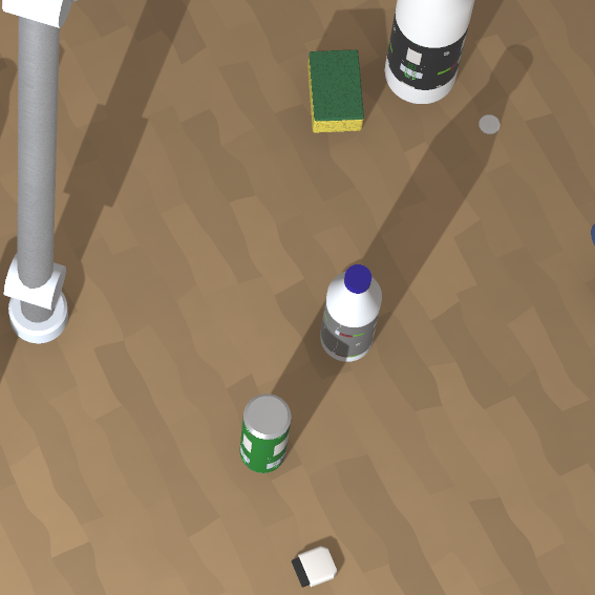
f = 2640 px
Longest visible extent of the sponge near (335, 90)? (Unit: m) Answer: ~0.1 m
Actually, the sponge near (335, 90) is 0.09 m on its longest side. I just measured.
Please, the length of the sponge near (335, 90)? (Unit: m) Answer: 0.09 m
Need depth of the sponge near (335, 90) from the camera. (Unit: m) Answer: ~2.9 m
